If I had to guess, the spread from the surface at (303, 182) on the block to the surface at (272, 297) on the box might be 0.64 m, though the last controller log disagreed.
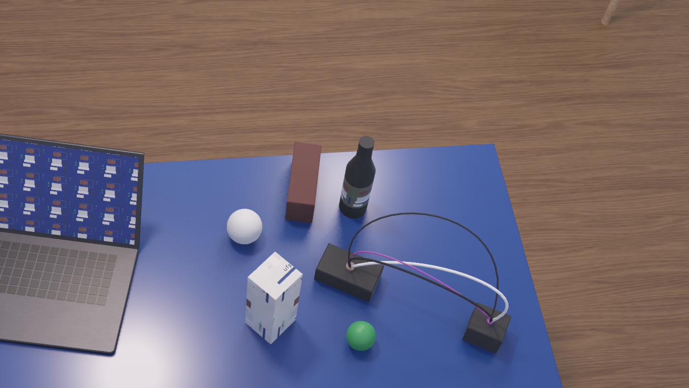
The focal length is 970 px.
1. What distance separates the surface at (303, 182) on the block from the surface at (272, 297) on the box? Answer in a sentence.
Measured in 3D, the distance from the surface at (303, 182) on the block to the surface at (272, 297) on the box is 0.35 m.
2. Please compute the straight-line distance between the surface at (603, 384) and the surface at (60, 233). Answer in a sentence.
A string stretched from the surface at (603, 384) to the surface at (60, 233) would measure 1.55 m.
